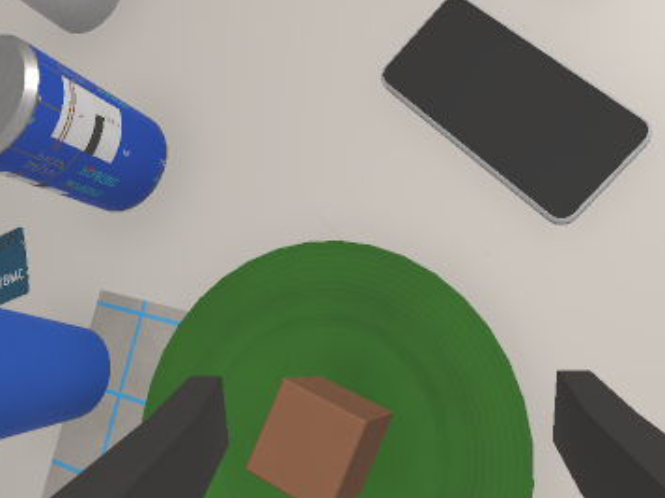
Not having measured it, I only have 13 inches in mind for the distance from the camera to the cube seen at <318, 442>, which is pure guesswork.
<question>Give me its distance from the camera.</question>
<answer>The depth of the cube seen at <318, 442> is 10.1 inches.</answer>
